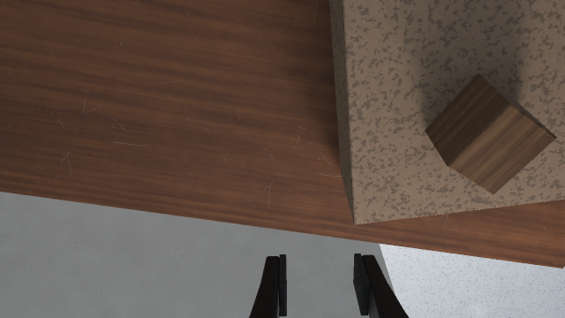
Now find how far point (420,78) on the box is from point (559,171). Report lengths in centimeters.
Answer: My estimate is 12.4 cm.
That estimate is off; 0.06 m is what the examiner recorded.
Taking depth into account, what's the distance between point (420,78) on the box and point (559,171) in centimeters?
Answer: I get 6 cm.
